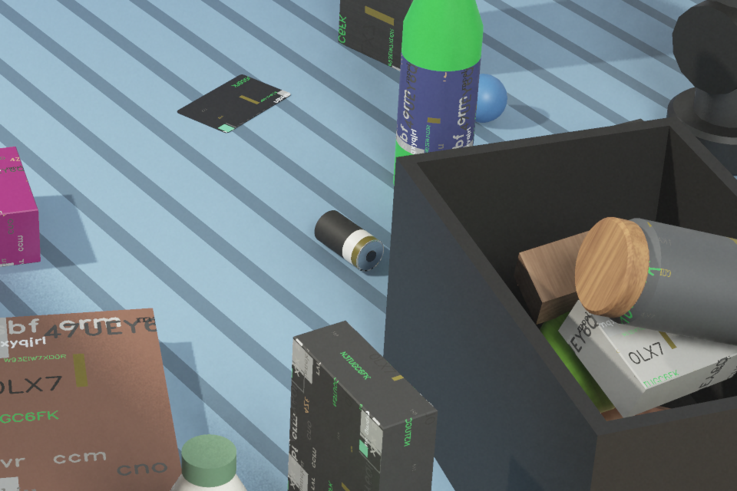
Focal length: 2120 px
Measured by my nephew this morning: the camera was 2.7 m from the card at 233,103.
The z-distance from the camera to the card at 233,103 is 2.7 m.
